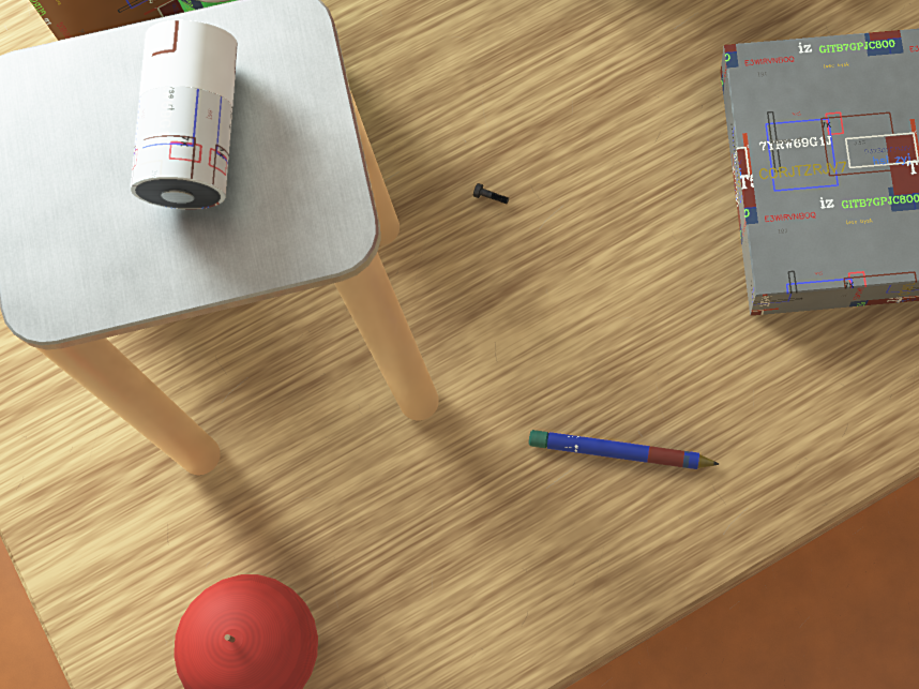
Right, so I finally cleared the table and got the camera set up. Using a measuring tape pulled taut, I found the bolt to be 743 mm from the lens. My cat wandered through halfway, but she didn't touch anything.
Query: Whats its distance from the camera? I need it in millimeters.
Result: The bolt sits 743 mm from the camera.
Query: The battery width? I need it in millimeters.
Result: Width-wise, the battery comes in at 27 mm.
